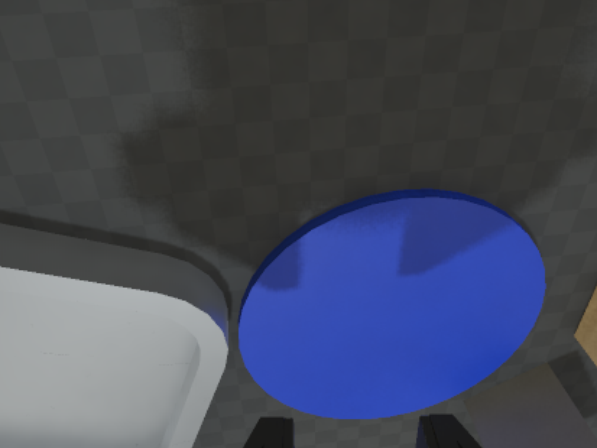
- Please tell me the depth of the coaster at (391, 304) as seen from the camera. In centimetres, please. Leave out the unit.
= 14.2
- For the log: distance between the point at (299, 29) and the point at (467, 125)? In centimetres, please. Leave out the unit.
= 4.5
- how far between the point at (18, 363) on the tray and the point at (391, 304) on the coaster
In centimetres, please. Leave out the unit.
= 10.5
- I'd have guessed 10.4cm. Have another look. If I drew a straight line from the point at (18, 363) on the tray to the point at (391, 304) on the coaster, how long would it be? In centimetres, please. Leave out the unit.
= 10.5
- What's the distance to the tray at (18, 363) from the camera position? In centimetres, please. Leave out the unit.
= 13.9
